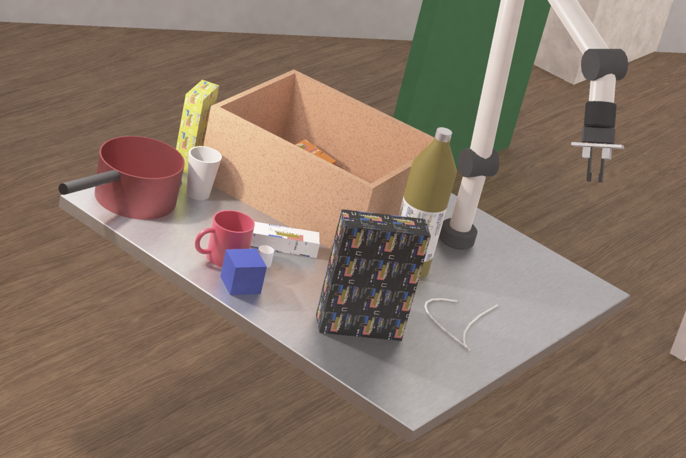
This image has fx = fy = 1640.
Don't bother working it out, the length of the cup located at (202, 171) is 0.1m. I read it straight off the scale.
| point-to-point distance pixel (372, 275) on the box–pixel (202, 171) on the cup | 0.5m |
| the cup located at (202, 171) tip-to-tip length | 0.1m |
